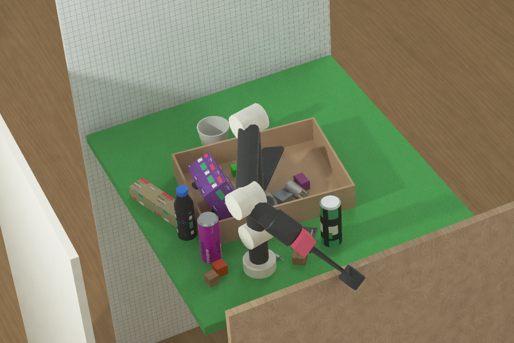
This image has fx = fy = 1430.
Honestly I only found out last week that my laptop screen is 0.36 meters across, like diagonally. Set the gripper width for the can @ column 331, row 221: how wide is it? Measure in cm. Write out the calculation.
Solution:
Distance from the camera ≈ 352.1 cm
Edges: (320, 221), (341, 221)
Size in pixels = 341 - 320 = 21 px
Real size = distance from the camera * size in pixels / focal length = 352.1 * 21 / 1430 = 5.2 cm
